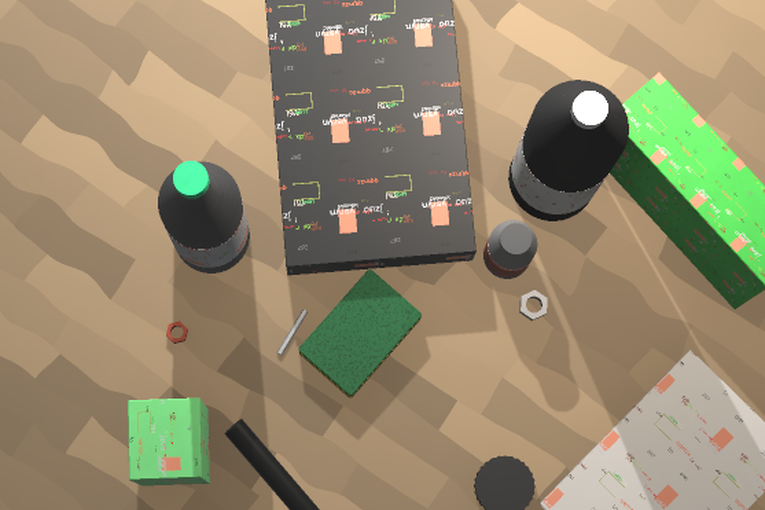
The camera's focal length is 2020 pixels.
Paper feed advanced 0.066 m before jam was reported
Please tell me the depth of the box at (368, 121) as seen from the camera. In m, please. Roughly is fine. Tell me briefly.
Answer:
2 m or so.
